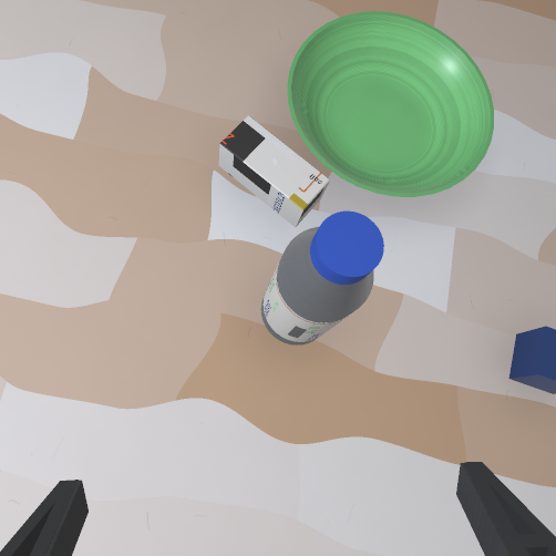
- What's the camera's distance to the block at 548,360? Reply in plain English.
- The block at 548,360 is at a depth of 0.326 meters.
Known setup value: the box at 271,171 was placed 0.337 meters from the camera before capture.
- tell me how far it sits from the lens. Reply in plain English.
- Measured from the camera, the box at 271,171 is 0.337 meters away.
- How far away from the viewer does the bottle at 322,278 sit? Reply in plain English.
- Relative to the camera, the bottle at 322,278 sits at a depth of 0.228 meters.
